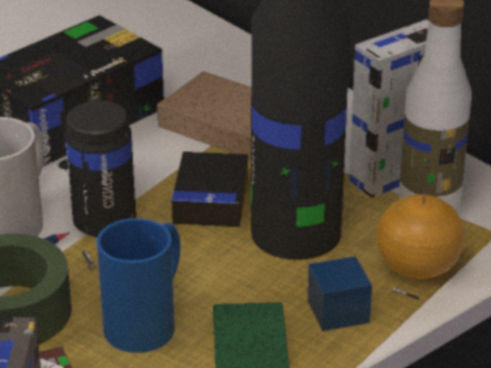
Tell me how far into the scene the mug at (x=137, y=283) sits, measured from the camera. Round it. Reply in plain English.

Seen from the camera, the mug at (x=137, y=283) lies at a depth of 130 cm.

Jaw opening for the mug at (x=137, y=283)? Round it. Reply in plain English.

The mug at (x=137, y=283) measures 6 cm across.

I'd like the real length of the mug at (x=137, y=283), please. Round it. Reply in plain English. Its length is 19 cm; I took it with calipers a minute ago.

Along its longest axis, the mug at (x=137, y=283) measures 19 cm.

